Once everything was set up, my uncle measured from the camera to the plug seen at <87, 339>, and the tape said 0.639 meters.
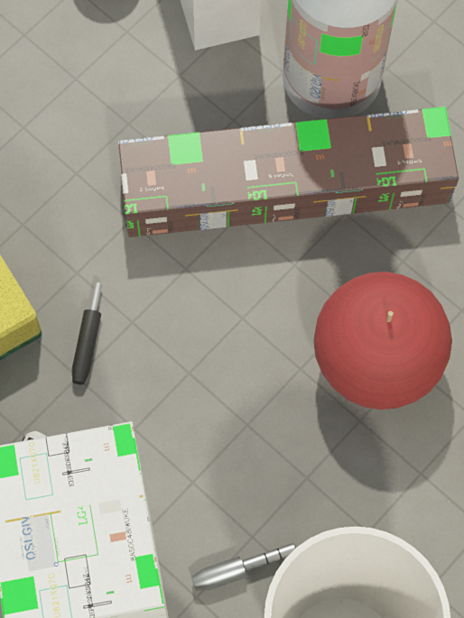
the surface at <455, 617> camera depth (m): 0.61
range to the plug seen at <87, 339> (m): 0.639
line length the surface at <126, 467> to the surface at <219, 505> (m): 0.147
